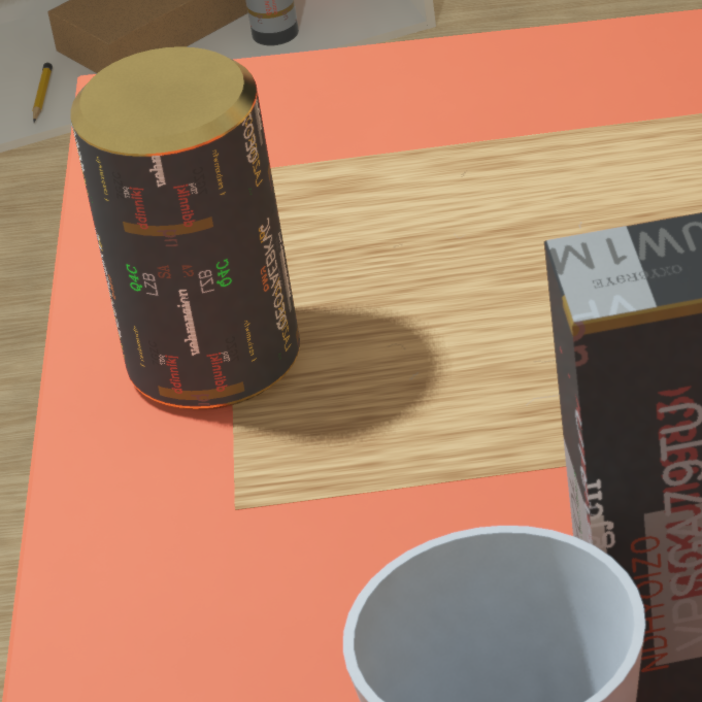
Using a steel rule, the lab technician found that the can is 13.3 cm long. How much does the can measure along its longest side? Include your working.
True size = 13.3 cm, as given
There's nothing to calculate: the length is 13.3 cm.
